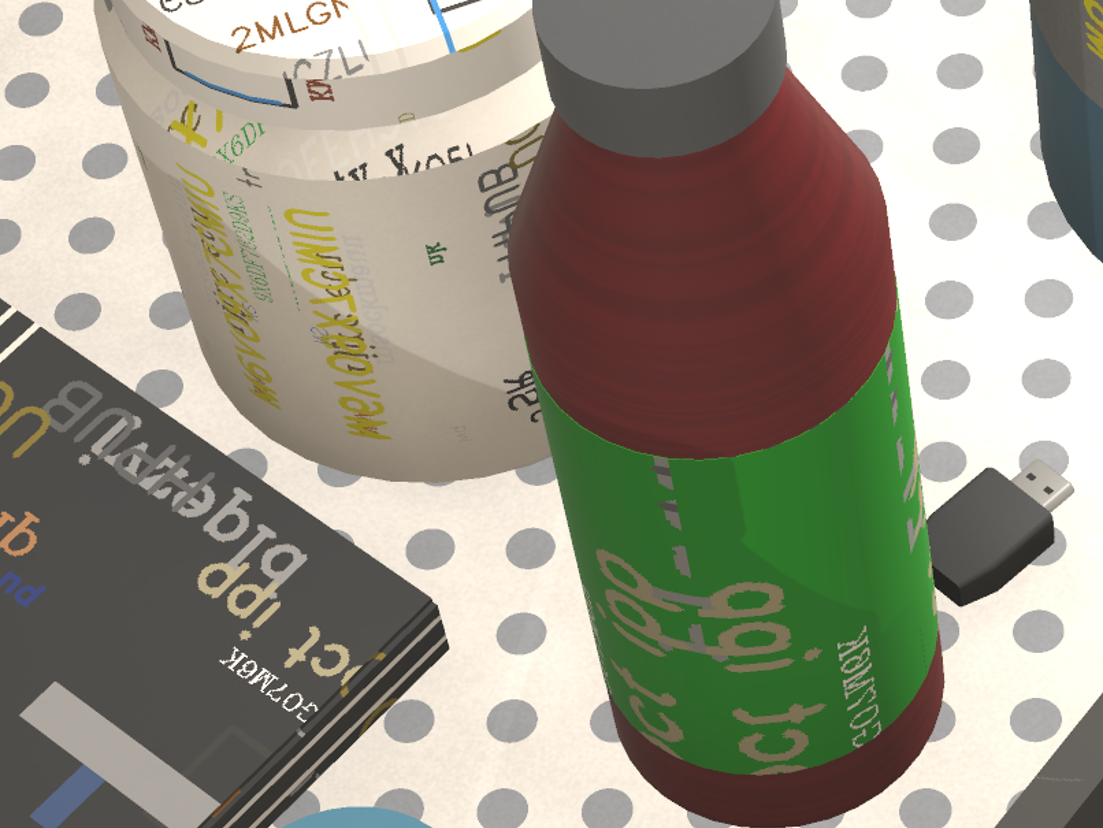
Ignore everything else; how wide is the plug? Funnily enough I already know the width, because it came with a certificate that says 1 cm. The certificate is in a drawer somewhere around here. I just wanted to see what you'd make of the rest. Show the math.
Physical size = 1.0 cm, as given
Answer: 1.0 cm
